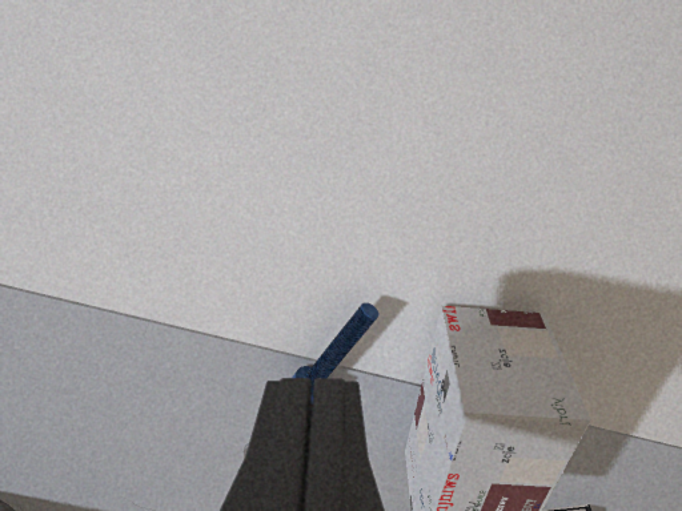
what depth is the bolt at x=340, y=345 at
about 21.5 cm
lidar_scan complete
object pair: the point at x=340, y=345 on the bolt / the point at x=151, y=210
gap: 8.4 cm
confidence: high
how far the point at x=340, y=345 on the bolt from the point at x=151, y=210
8.4 cm
